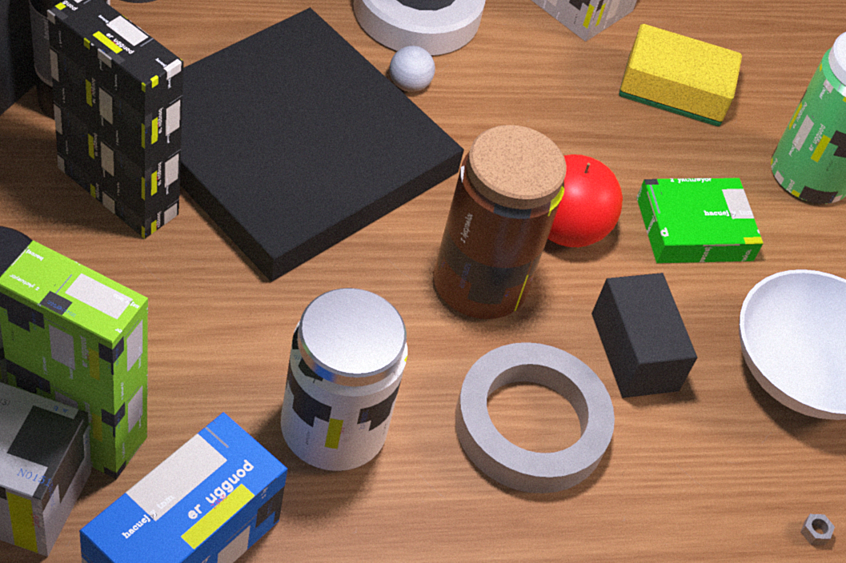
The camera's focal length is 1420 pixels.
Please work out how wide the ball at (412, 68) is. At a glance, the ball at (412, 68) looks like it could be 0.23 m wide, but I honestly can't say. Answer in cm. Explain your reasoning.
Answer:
Depth ≈ 122.5 cm
Edge pixels: (390, 68), (434, 68)
Size in the image = 434 − 390 = 44 px
Actual size = depth × size in the image ÷ focal length = 122.5 × 44 ÷ 1420 = 3.8 cm
